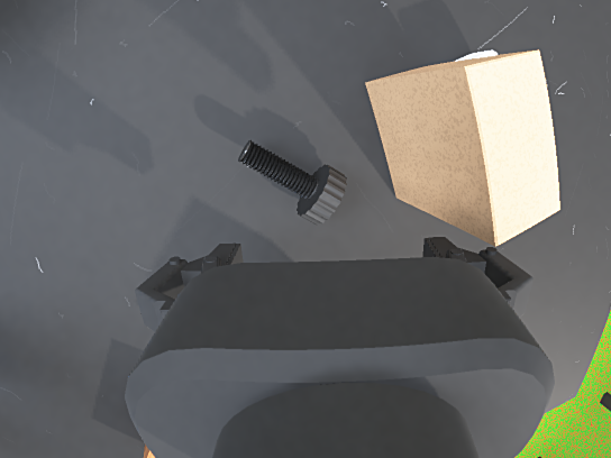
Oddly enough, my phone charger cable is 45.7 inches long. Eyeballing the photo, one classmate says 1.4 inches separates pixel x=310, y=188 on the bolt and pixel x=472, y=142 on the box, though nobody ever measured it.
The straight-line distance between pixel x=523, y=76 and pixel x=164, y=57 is 6.2 inches.
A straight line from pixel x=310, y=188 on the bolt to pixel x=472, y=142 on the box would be 3.2 inches long.
